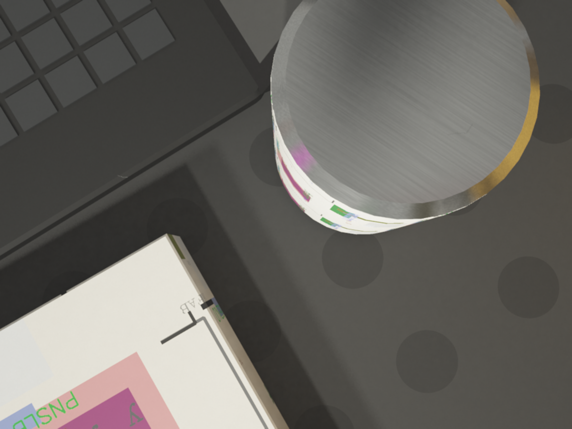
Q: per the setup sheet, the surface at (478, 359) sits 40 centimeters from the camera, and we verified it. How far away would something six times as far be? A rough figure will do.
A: 240 centimeters.
